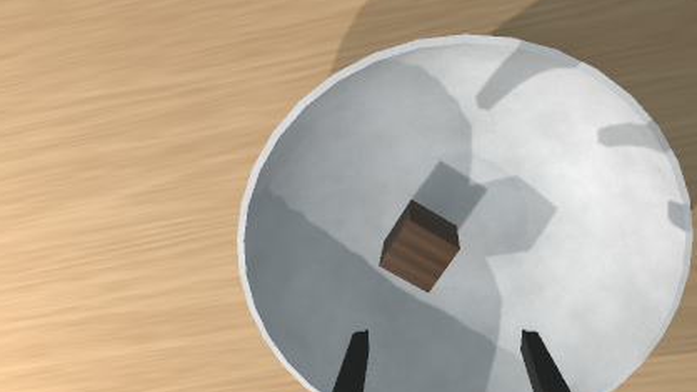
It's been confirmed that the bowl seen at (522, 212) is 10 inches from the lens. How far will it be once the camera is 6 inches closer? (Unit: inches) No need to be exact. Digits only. 4
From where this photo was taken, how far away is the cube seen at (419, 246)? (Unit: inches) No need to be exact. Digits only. 9
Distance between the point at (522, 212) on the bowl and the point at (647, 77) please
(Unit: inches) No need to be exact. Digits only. 4
